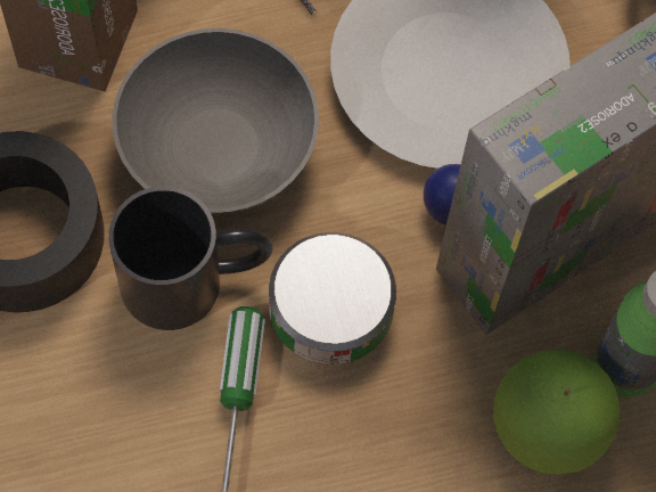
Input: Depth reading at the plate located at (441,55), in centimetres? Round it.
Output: 120 cm
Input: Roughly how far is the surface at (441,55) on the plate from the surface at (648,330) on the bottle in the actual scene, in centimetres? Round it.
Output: 29 cm
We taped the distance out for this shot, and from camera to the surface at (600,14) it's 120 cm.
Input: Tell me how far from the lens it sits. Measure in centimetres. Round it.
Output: 120 cm
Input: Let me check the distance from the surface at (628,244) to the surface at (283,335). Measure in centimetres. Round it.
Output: 25 cm
